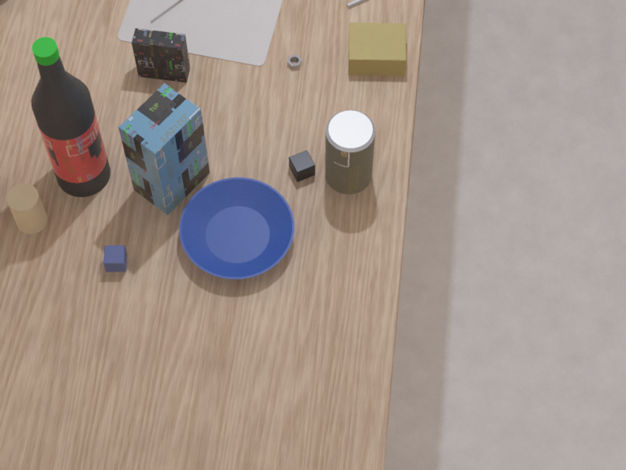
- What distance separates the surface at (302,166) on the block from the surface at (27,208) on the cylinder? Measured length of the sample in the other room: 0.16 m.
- 0.38 m.
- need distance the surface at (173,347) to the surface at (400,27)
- 0.58 m.
